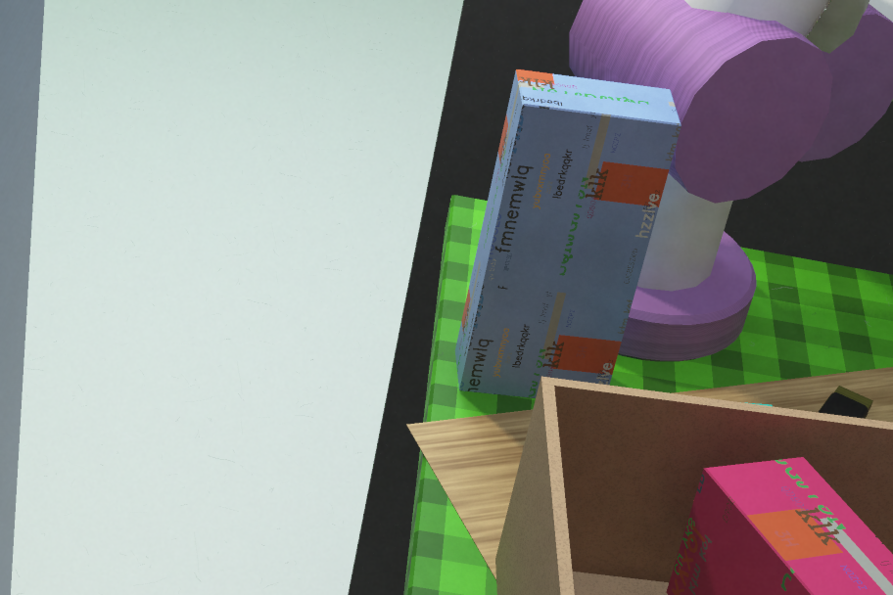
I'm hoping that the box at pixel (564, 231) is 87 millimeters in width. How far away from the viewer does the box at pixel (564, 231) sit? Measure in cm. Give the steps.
Physical size ≈ 9.1 cm
Opposite edges: (482, 222), (644, 257)
Size in pixels = √((644 - 482)² + (257 - 222)²) = 166 px
Focal length ≈ 1970 px
Distance from the camera = focal length · physical size / size in pixels = 1970 · 9.1 / 166 = 108.0 cm
